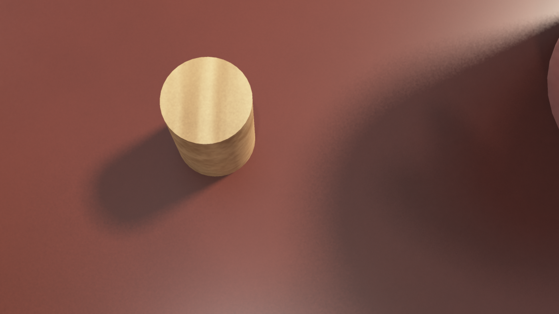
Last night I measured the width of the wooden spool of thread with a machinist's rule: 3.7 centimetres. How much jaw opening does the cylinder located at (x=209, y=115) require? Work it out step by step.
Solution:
Distance from the camera ≈ 20.0 cm
Endpoints: (164, 119), (253, 113)
Size in the image = √((253 - 164)² + (119 - 113)²) = 89 px
Focal length ≈ 700 px
True size = distance from the camera · size in the image / focal length = 20.0 · 89 / 700 = 2.5 cm
